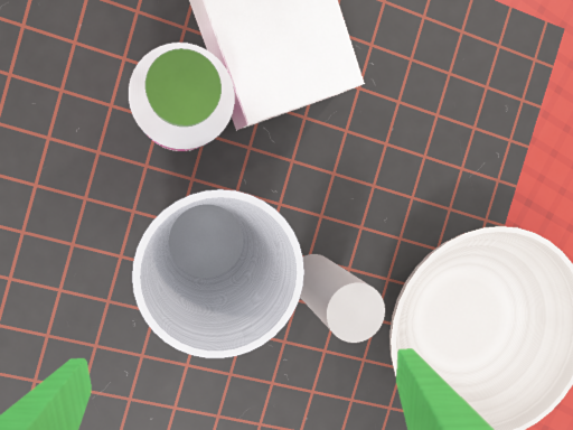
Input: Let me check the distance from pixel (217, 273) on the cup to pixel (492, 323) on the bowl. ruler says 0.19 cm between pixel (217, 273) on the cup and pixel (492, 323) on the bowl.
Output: That 0.19 cm doesn't fit this picture. I'd estimate 0.189 m.
